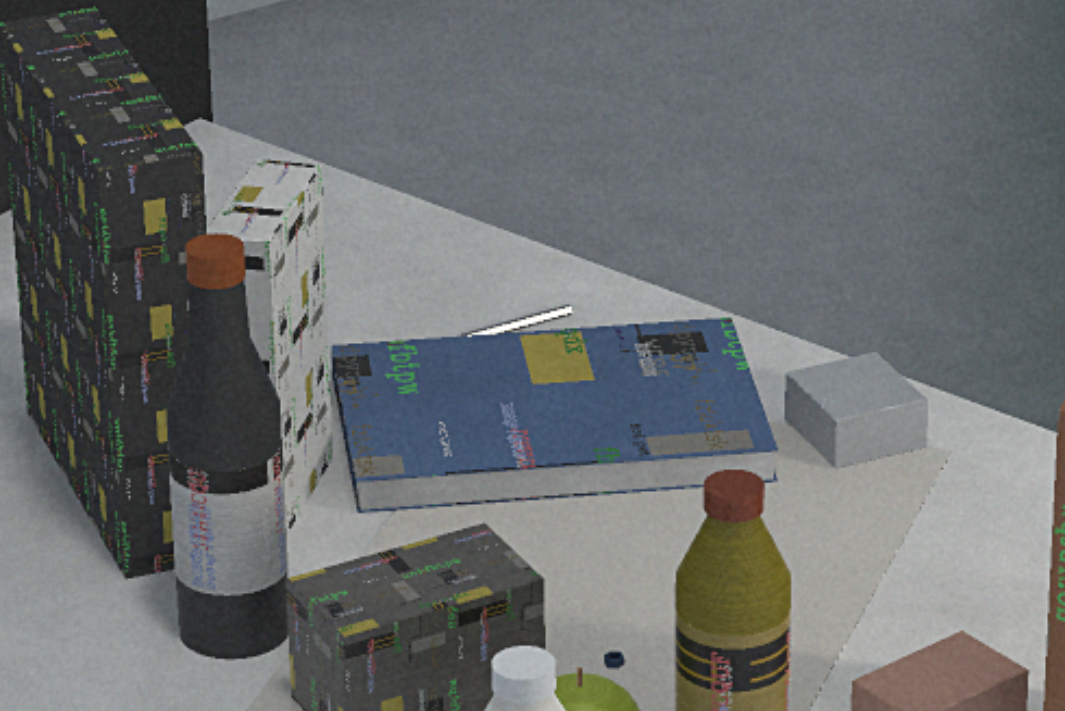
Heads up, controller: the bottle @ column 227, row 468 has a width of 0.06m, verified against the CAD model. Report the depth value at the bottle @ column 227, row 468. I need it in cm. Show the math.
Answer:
Physical size = 6.0 cm, as given
Endpoints: (168, 449), (280, 442)
Size in pixels = √((280 − 168)² + (449 − 442)²) = 112 px
Focal length ≈ 4590 px
Depth = focal length × physical size / size in pixels = 4590 × 6.0 / 112 = 245.9 cm
